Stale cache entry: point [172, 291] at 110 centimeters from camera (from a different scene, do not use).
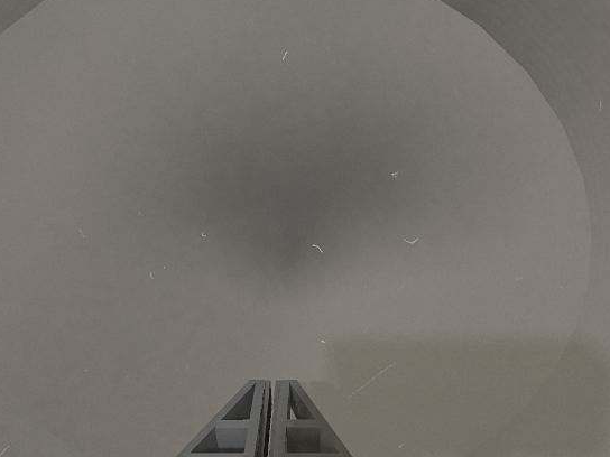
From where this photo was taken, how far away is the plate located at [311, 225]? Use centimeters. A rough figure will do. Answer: The range from the camera to the plate located at [311, 225] is 13 centimeters.
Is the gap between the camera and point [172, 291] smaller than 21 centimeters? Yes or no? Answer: Yes
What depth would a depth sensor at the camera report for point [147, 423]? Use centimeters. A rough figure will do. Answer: The camera is separated from point [147, 423] by 16 centimeters.
